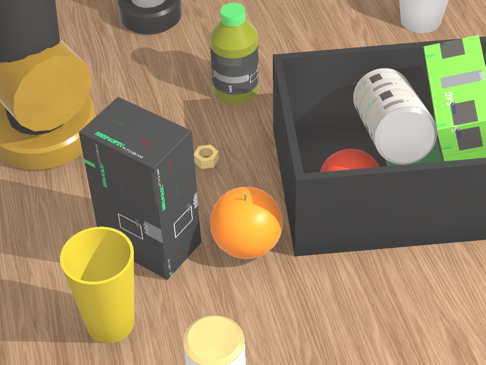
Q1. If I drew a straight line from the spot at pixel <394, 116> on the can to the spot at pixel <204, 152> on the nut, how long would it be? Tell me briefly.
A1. Around 263 millimetres.

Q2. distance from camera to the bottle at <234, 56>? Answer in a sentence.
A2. The camera is 1225 millimetres from the bottle at <234, 56>.

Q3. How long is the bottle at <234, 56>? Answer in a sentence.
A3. That's around 131 millimetres.

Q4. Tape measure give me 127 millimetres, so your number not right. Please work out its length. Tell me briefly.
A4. Based on your figure, 127 millimetres.

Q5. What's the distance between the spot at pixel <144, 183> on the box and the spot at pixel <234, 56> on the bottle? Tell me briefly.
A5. 283 millimetres

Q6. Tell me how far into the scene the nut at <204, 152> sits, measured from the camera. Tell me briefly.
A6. 1173 millimetres from the camera.

